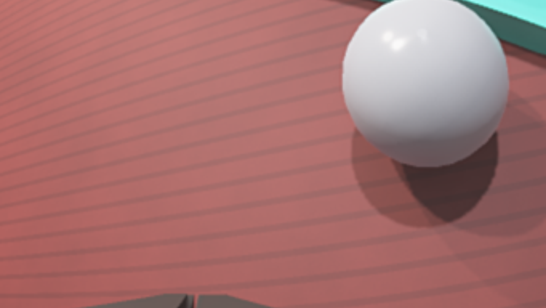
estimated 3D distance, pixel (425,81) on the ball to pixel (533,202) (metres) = 0.07
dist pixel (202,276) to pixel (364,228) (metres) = 0.068
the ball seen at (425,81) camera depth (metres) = 0.119
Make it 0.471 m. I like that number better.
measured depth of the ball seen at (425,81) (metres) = 0.119
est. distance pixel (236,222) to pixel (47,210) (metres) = 0.112
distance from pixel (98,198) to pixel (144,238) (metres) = 0.037
